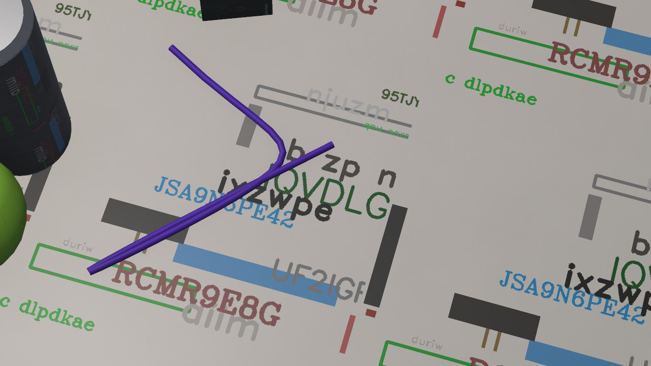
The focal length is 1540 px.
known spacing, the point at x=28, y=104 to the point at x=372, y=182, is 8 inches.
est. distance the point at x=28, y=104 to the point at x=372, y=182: 8 inches
